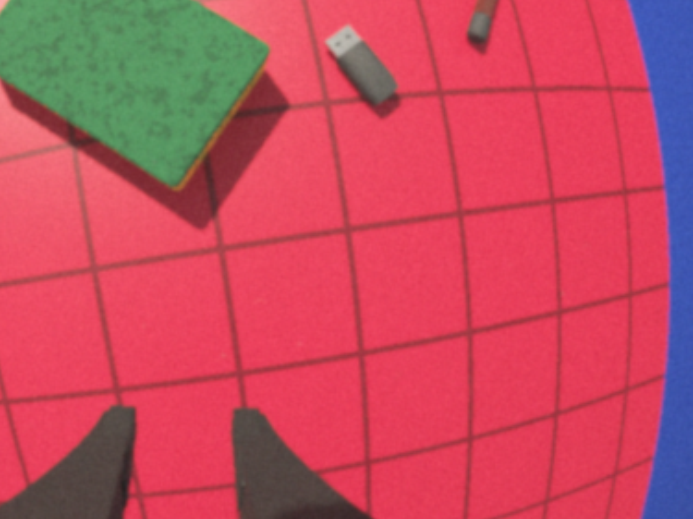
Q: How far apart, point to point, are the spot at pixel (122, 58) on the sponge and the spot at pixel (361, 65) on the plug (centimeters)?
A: 9.8
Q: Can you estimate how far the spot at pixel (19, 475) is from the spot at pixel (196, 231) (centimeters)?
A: 14.8
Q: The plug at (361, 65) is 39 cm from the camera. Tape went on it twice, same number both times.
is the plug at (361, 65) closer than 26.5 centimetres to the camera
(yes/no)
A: no
